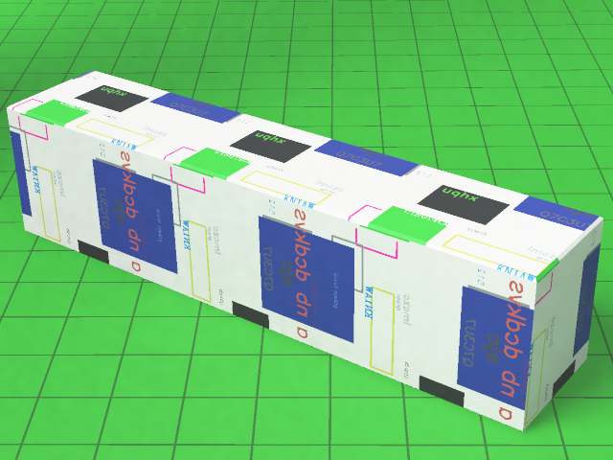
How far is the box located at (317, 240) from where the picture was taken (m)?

0.321 metres

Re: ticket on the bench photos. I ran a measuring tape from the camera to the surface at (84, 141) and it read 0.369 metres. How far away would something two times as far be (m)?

0.738 metres

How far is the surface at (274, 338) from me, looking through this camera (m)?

0.35 metres

